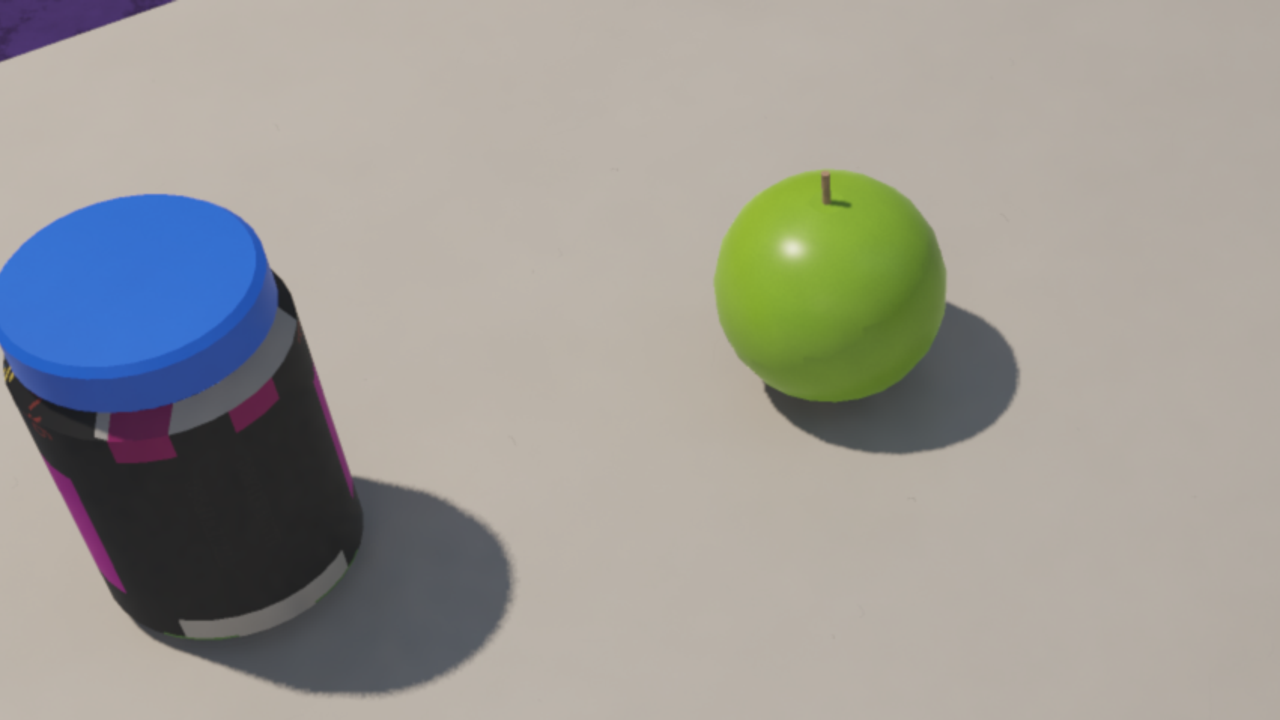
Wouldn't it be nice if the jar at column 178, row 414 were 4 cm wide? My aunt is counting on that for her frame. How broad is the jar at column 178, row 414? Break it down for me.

Distance: about 49.8 cm
Edge pixels: (54, 478), (308, 351)
Size in the image = sqrt((308 - 54)^2 + (478 - 351)^2) = 284 px
Focal length: about 2000 px
True size = distance * size in the image / focal length = 49.8 * 284 / 2000 = 7.1 cm
